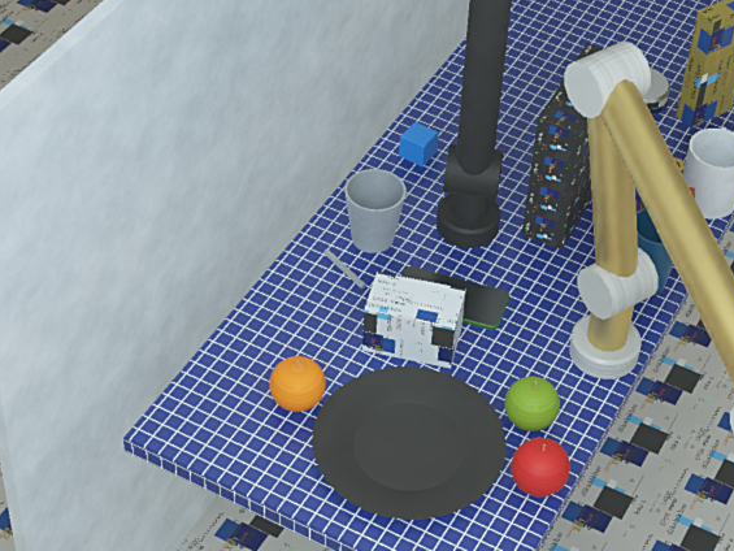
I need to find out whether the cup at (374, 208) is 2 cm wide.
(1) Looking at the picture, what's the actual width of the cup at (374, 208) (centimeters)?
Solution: I'd say 7 cm.
